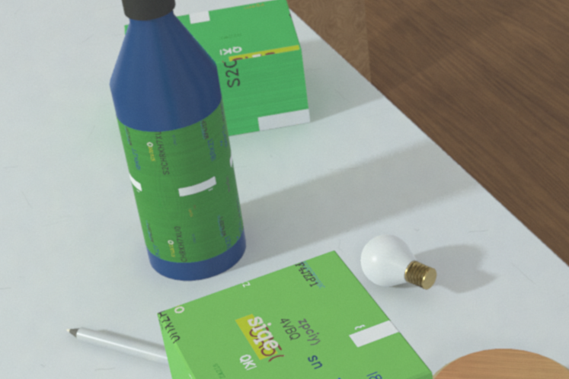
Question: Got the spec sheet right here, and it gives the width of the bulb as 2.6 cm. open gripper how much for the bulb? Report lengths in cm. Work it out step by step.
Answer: True size = 2.6 cm (as stated)
Answer: 2.6 cm
